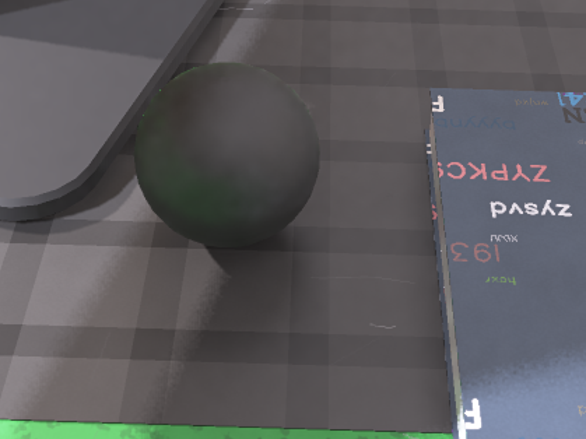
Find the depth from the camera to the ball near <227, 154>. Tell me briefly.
Around 28.8 cm.
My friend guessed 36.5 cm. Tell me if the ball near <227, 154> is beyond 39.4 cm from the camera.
nope
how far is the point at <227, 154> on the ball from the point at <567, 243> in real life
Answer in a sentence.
My estimate is 10.3 cm.
